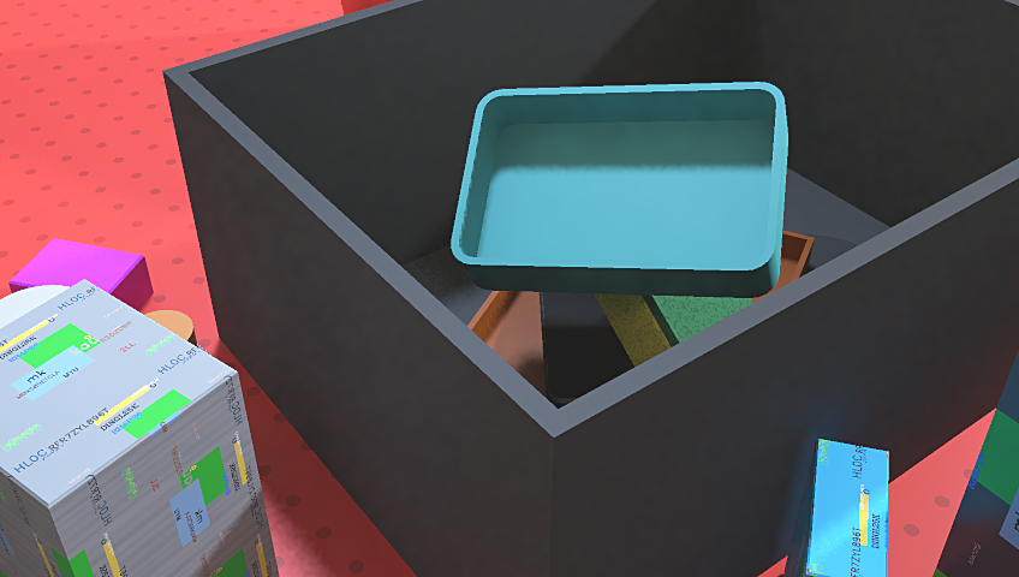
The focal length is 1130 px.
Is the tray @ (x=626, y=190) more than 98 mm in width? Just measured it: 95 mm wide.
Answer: no
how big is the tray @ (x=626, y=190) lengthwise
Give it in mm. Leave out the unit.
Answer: 142
